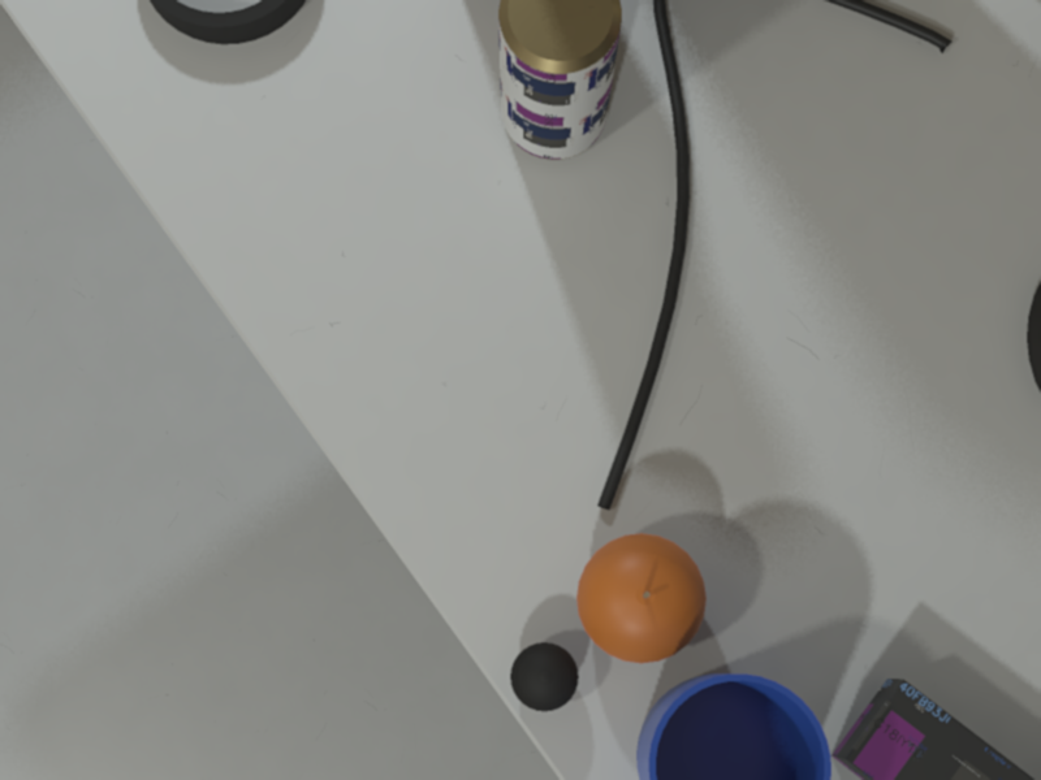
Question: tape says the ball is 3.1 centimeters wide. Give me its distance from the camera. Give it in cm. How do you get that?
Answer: Actual size ≈ 3.1 cm, as given
Edge pixels: (520, 652), (568, 700)
Size in pixels = sqrt((568 - 520)^2 + (700 - 652)^2) = 68 px
Focal length ≈ 1740 px
Distance = focal length * actual size / size in pixels = 1740 * 3.1 / 68 = 79.3 cm
